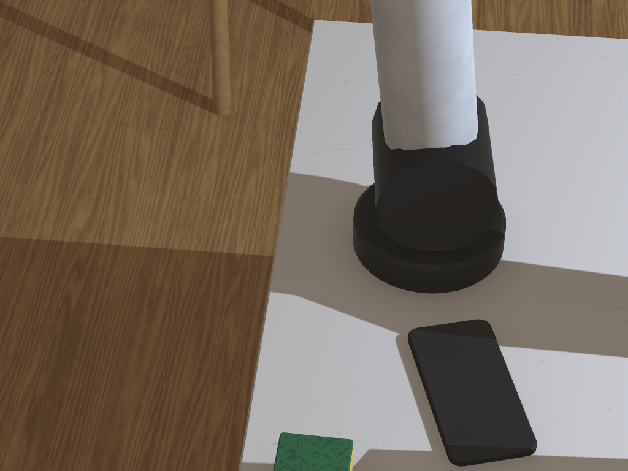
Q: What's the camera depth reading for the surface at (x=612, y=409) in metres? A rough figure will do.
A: 1.4 meters.
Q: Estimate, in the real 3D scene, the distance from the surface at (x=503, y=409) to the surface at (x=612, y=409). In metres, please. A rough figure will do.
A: 0.1 meters.
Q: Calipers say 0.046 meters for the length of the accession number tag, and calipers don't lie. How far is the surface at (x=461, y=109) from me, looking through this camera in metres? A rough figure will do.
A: 1.4 meters.
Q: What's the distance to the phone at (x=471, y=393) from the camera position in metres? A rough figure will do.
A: 1.4 meters.
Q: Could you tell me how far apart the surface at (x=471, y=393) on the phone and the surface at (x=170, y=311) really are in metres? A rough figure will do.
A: 1 meter.
